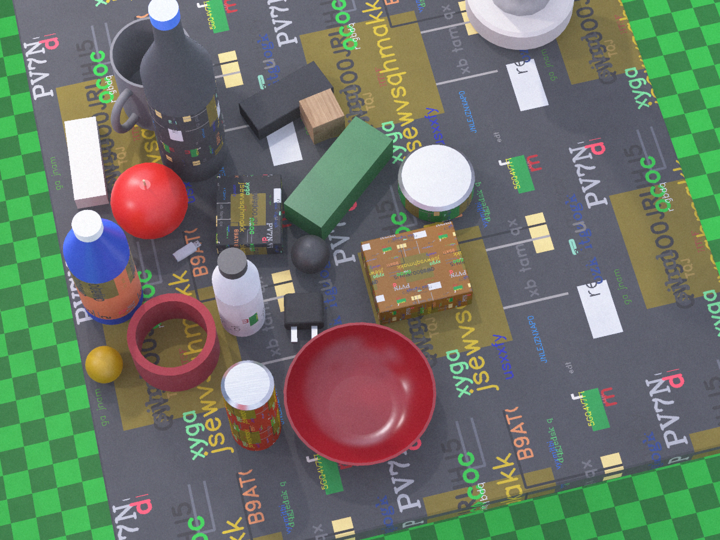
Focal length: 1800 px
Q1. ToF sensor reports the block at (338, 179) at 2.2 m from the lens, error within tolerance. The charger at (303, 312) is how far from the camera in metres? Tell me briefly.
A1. Depth: 2.15 m.

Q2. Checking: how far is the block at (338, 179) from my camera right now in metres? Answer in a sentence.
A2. It's 2.2 m away.

